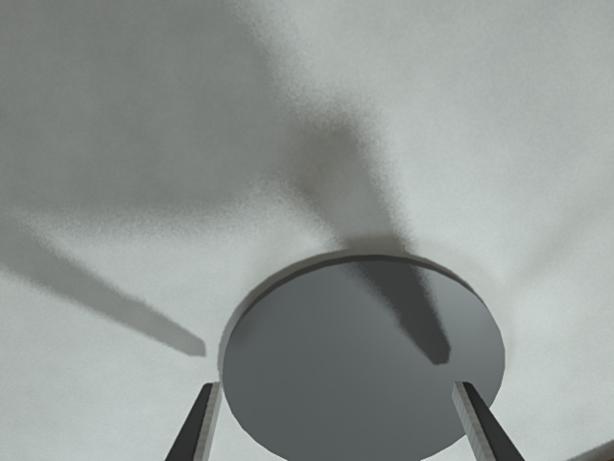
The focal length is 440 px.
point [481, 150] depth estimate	123 millimeters
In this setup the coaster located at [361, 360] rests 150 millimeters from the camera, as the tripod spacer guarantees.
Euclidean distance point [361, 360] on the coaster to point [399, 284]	33 millimeters
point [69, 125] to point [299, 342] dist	94 millimeters
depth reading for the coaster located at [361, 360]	150 millimeters
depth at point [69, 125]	117 millimeters
